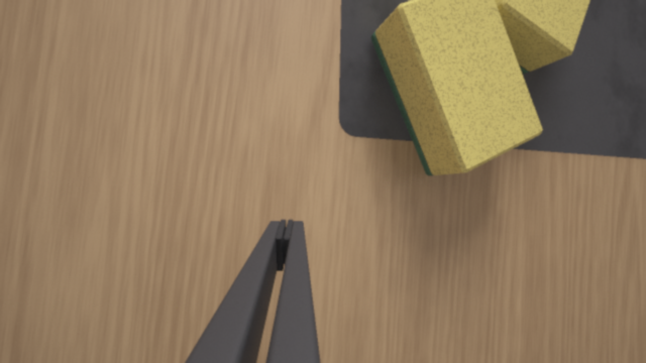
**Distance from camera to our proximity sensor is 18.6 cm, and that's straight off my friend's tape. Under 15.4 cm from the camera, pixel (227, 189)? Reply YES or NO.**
NO

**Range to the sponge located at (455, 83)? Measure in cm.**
19.2 cm

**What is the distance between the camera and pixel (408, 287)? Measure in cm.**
22.2 cm

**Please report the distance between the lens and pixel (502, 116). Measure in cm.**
20 cm

